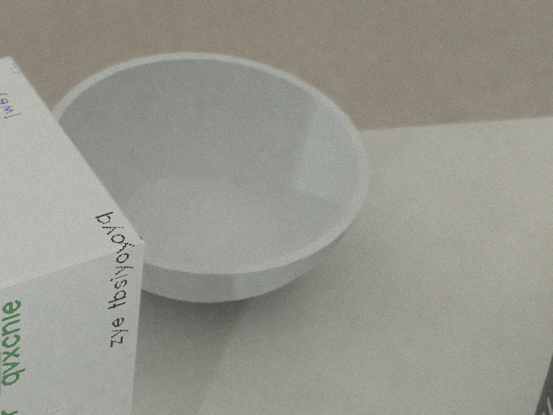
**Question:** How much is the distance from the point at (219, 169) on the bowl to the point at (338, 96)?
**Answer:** My estimate is 0.435 m.

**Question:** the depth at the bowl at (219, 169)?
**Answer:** I'd estimate 0.553 m.

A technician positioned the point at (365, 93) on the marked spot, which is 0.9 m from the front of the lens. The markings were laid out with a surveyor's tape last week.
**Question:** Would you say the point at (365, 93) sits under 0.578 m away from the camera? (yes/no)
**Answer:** no

